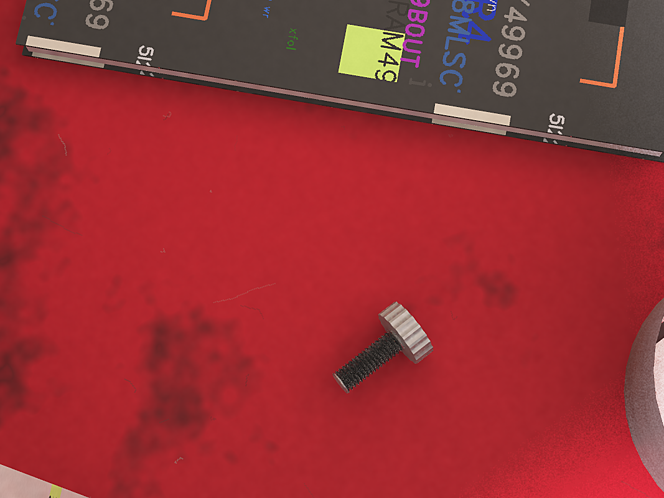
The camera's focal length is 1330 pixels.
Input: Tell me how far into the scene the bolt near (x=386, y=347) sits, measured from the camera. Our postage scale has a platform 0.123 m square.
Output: Around 0.405 m.
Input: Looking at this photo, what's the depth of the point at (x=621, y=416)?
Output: Around 0.413 m.
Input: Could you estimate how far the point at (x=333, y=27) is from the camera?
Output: Around 0.434 m.
